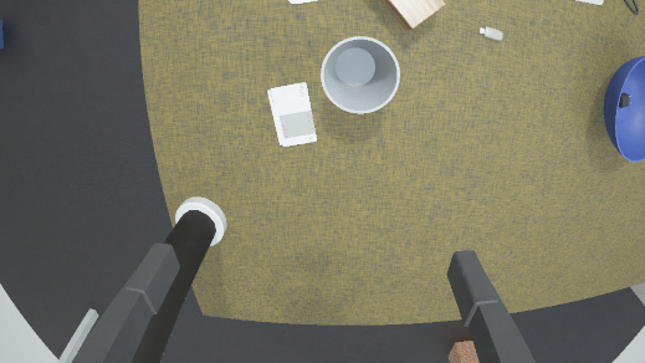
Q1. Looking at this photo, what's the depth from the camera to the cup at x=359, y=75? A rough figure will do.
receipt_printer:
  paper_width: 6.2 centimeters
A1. 39 centimeters

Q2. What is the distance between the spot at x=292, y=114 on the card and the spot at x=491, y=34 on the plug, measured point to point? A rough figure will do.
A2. 30 centimeters

